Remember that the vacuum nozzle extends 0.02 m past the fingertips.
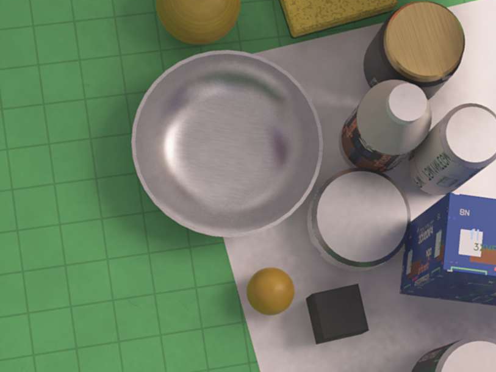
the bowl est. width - 0.16 m
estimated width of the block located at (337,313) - 0.04 m
